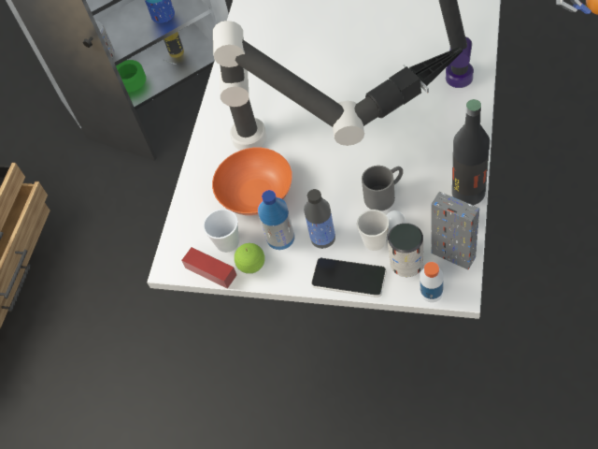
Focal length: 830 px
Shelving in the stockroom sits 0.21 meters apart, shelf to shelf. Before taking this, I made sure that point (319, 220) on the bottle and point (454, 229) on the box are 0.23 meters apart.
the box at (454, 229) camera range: 1.36 meters.
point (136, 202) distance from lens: 2.23 meters.
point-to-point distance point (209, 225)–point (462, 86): 0.58 meters.
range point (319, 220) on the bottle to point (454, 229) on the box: 0.23 meters.
